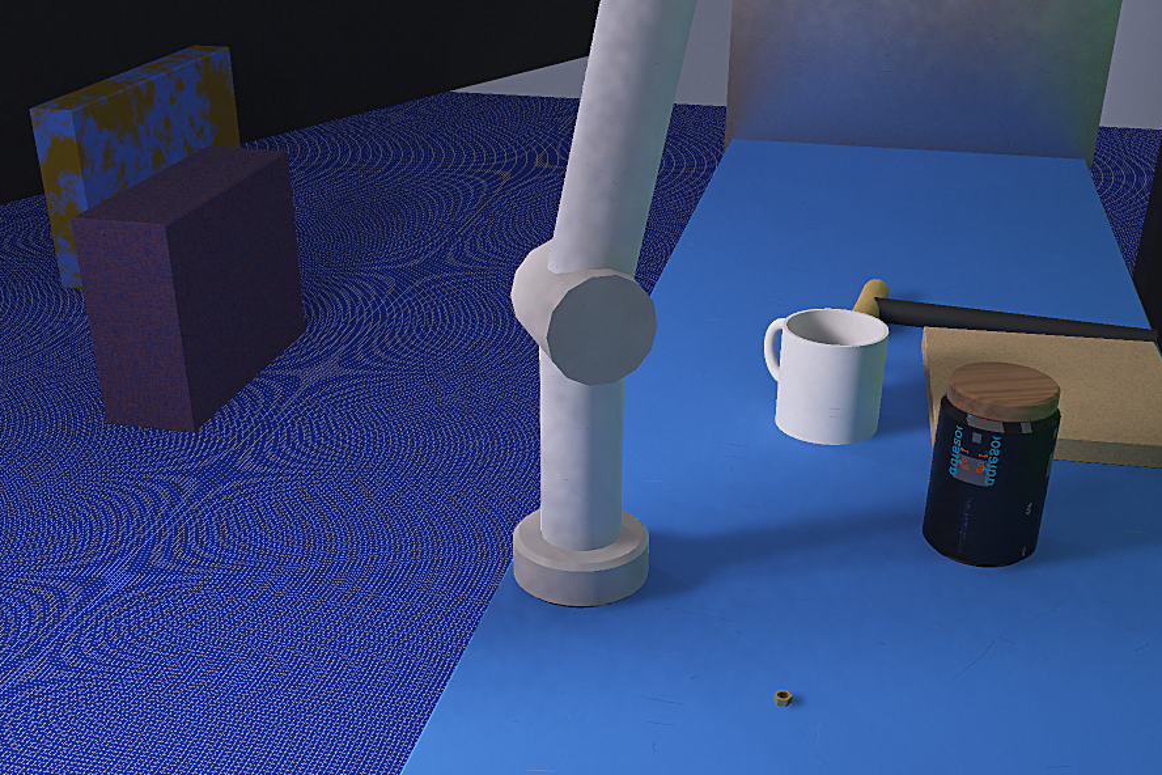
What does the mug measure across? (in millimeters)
90 mm

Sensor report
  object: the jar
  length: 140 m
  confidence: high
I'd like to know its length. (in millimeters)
It looks closer to 143 mm, so I'd double-check that 140 m.

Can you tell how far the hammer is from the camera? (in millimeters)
1345 mm

